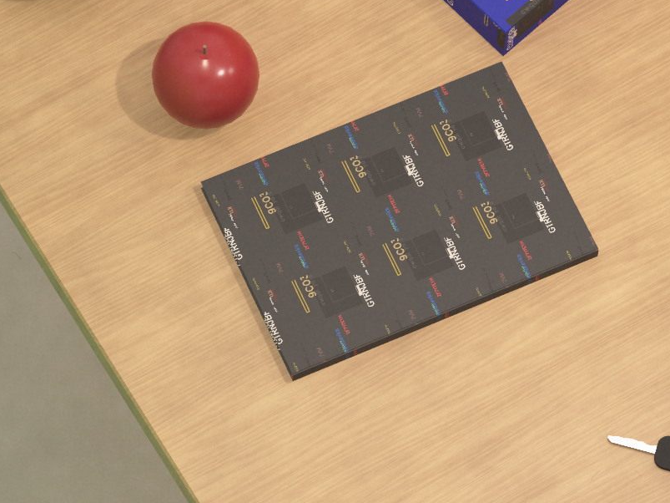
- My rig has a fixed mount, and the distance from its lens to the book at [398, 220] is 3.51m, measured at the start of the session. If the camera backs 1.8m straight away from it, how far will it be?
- 5.31m
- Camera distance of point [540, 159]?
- 3.53m
